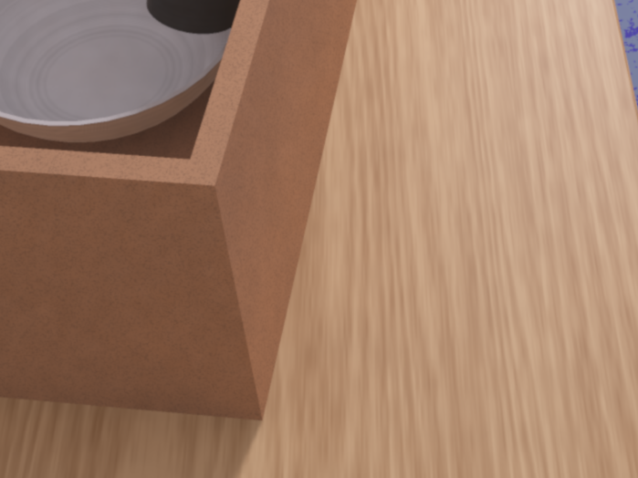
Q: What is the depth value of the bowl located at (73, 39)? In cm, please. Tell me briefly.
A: Seen from the camera, the bowl located at (73, 39) lies at a depth of 82.2 centimetres.
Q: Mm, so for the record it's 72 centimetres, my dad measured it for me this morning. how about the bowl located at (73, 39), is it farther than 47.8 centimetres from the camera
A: Yes
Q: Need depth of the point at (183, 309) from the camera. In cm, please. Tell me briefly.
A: The distance from the camera to the point at (183, 309) is 50.8 centimetres.
